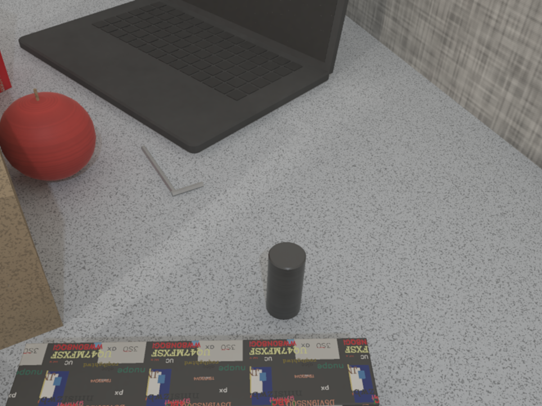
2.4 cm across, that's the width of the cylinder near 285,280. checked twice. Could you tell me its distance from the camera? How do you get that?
True span = 2.4 cm (from the question)
Edges: (267, 279), (303, 282)
Apparent span = √((303 - 267)² + (282 - 279)²) = 36 px
Focal length ≈ 550 px
Distance from the camera = focal length × true span / apparent span = 550 × 2.4 / 36 = 36.7 cm
